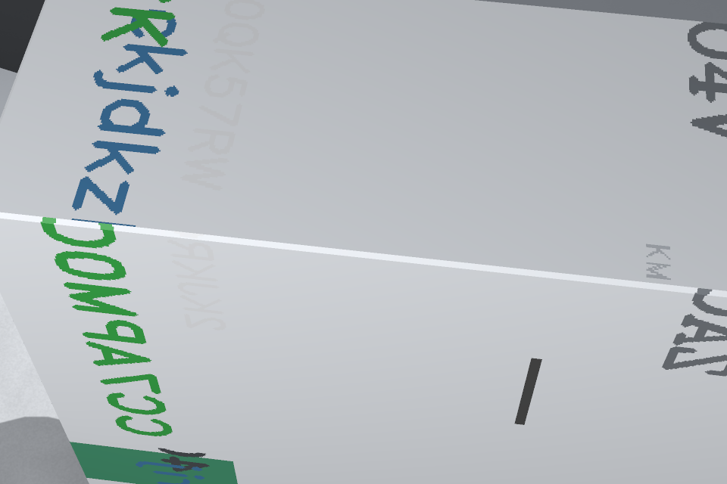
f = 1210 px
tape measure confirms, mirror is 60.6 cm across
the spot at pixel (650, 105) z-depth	23.5 cm
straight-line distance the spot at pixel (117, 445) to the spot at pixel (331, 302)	9.8 cm
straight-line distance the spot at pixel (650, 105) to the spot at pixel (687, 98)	0.8 cm
